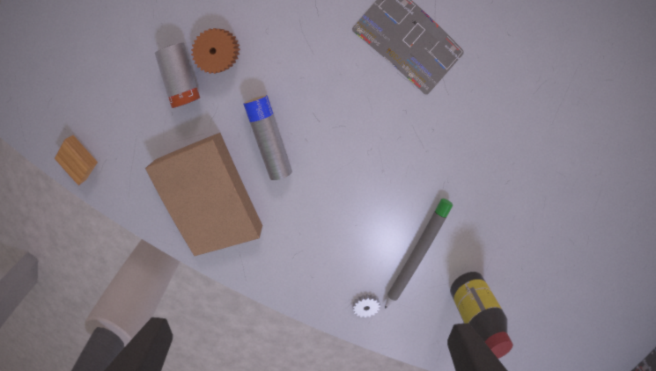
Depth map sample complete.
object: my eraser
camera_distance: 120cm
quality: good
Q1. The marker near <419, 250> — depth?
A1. Roughly 32.3cm

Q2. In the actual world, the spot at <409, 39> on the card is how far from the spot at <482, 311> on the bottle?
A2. Roughly 27.4cm

